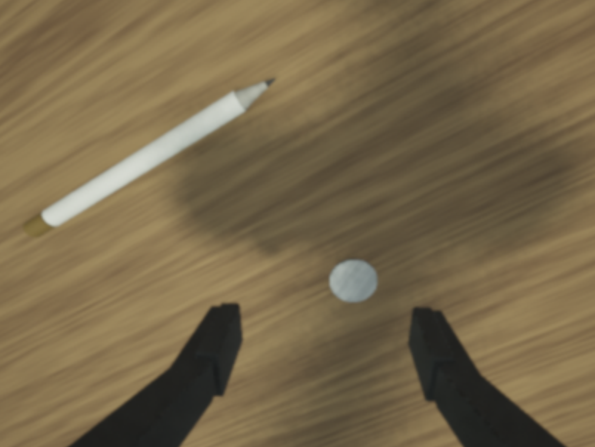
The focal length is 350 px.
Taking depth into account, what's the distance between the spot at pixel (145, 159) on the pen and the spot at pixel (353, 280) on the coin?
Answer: 3.9 inches
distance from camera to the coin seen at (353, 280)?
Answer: About 6.2 inches from the camera.
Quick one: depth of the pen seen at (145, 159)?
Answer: Its depth is about 5.6 inches.
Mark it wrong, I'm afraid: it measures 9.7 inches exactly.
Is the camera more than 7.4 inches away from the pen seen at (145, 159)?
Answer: Yes
